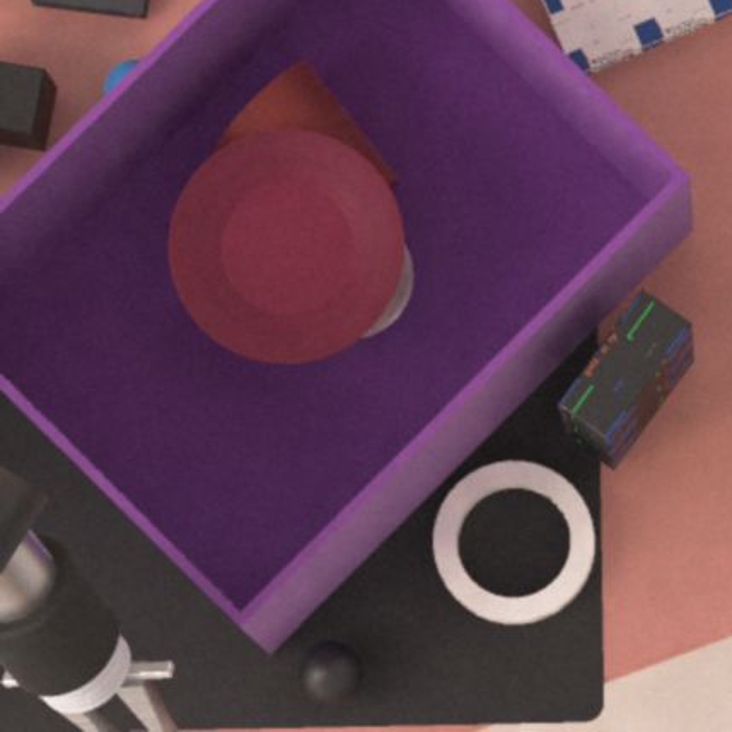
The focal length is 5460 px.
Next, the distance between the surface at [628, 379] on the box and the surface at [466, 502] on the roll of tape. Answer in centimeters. 20
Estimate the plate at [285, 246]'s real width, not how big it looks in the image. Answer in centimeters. 15
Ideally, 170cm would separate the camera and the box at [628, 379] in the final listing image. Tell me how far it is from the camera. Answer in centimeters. 347
